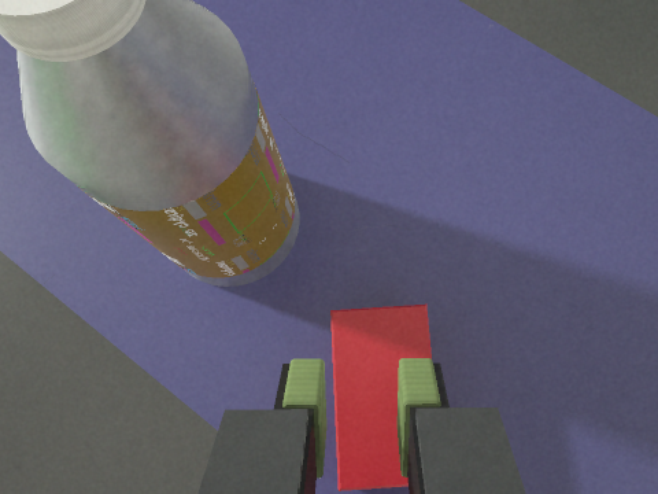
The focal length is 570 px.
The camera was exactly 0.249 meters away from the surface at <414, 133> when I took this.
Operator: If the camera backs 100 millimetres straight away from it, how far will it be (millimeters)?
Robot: 349 millimetres.
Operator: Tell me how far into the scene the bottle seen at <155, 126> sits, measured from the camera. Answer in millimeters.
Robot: Around 129 millimetres.
